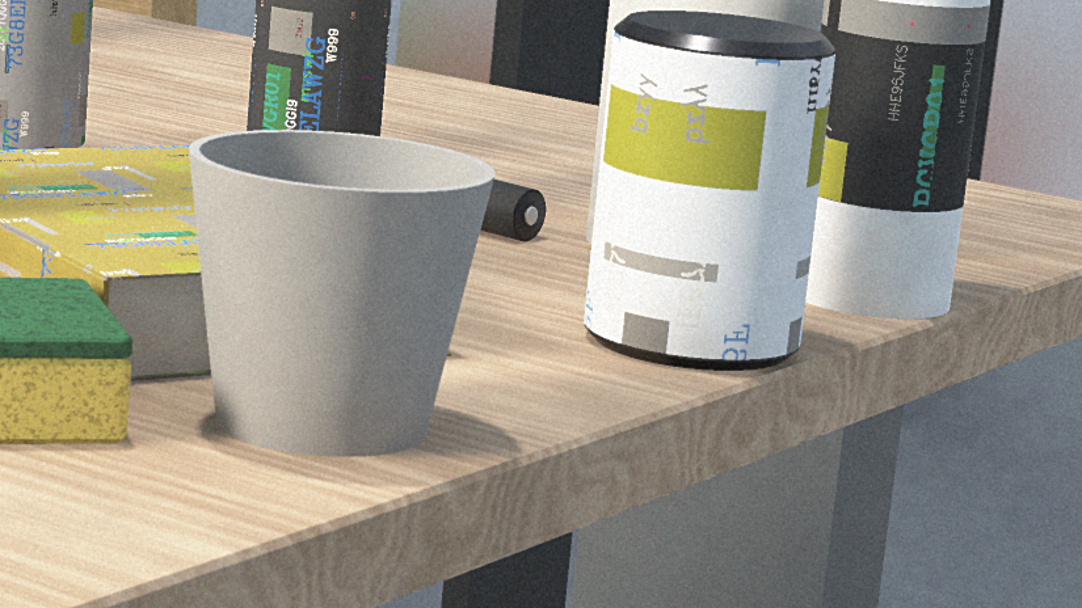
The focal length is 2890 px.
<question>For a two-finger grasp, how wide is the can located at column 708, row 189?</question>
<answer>Width-wise, the can located at column 708, row 189 comes in at 7.3 cm.</answer>
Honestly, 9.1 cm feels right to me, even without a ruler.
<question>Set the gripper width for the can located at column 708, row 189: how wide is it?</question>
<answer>The physical width of the can located at column 708, row 189 comes out to 7.3 cm.</answer>
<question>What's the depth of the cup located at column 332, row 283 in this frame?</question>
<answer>The camera is separated from the cup located at column 332, row 283 by 79.6 cm.</answer>
